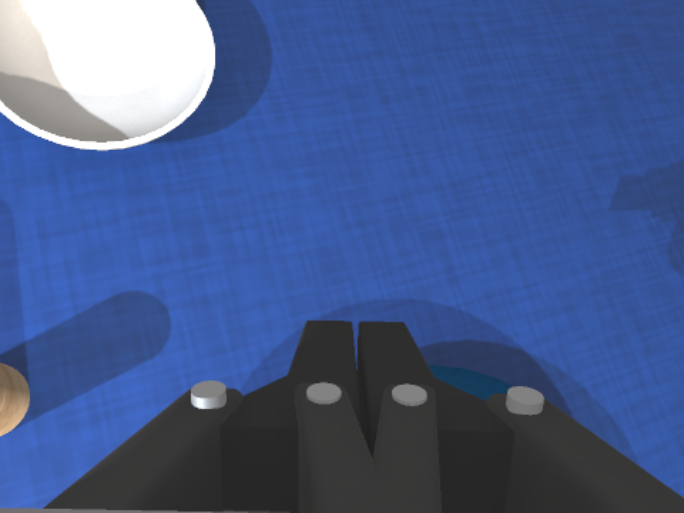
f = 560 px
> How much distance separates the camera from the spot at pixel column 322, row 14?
302 mm
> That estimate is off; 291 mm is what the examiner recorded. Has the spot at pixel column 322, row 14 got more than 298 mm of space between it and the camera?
no
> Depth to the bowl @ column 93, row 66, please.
244 mm
